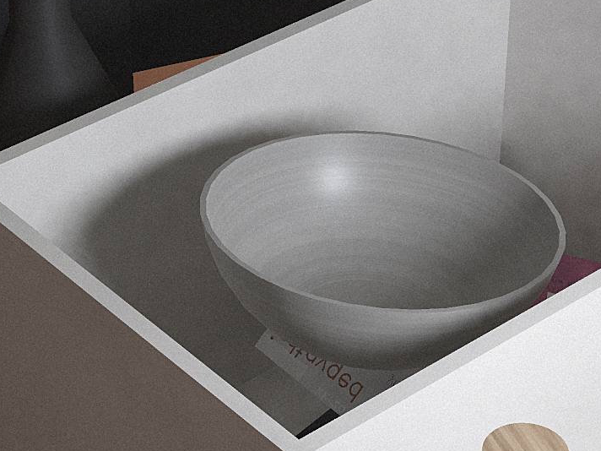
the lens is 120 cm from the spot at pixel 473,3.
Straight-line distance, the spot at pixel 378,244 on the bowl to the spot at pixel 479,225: 5.2 cm.
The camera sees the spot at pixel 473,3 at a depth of 120 cm.
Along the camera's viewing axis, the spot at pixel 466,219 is 107.6 cm out.
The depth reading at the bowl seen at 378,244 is 108.4 cm.
